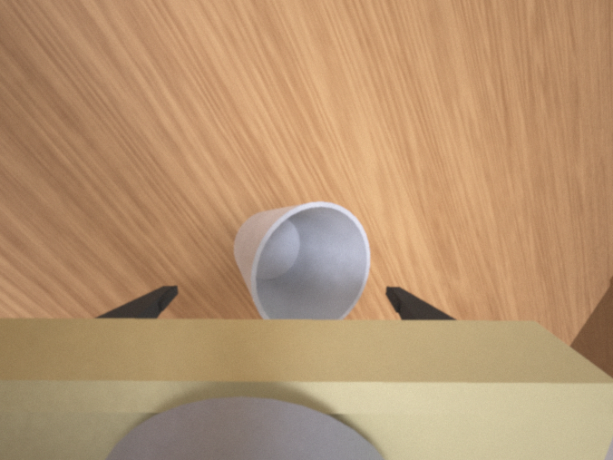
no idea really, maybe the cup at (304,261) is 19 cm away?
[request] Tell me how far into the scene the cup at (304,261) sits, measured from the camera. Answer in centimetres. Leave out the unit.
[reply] 26.5
